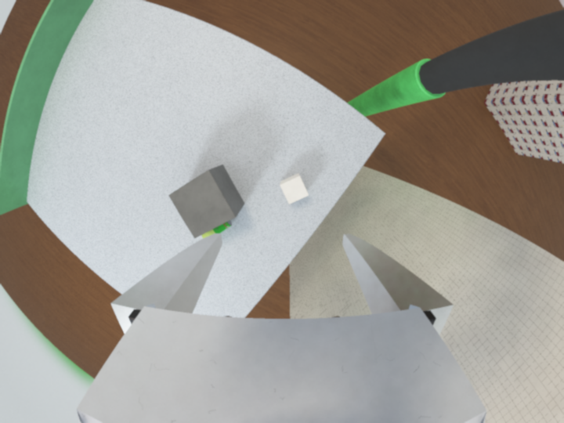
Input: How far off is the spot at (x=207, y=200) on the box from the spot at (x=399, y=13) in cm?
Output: around 168 cm
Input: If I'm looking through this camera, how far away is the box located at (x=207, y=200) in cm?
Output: around 39 cm
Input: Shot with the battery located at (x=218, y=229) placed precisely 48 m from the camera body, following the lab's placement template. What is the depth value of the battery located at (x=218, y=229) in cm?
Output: About 48 cm, going by the photo. Is 48 m a typo?
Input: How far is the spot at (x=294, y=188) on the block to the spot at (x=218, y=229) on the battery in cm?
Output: around 18 cm
